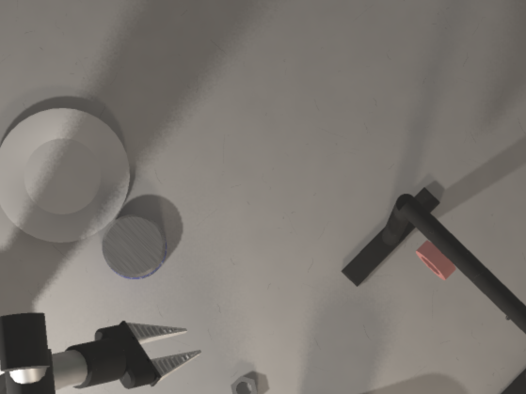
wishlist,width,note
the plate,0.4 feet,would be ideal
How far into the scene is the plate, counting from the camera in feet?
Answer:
9.2 feet
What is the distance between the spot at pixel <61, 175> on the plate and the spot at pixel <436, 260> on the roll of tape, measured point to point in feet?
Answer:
1.8 feet
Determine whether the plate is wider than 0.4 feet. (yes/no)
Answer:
yes
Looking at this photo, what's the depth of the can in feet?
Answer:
9 feet
